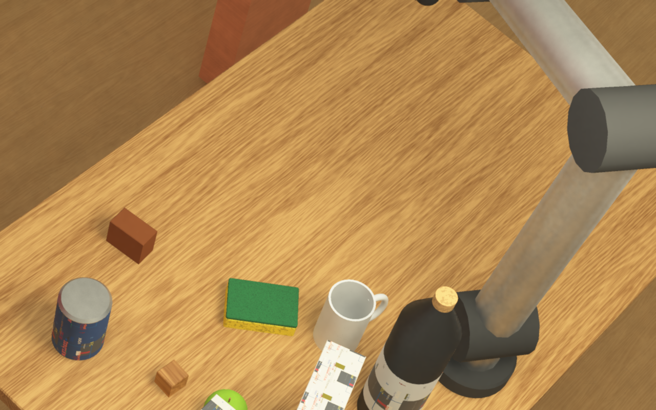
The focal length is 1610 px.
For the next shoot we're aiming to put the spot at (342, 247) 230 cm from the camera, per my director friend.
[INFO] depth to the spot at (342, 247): 247 cm
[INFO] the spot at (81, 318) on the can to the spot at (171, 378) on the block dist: 16 cm
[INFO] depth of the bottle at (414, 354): 212 cm
